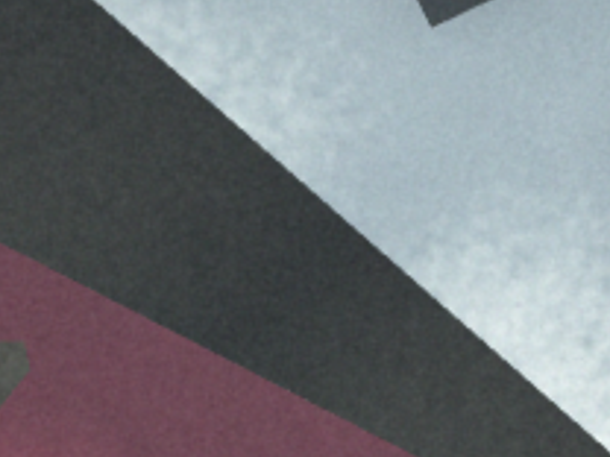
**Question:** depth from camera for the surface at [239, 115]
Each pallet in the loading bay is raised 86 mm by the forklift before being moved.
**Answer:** I'd estimate 414 mm.

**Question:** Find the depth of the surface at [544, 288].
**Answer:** Depth: 420 mm.

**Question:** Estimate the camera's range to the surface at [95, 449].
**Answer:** Close to 1520 mm.

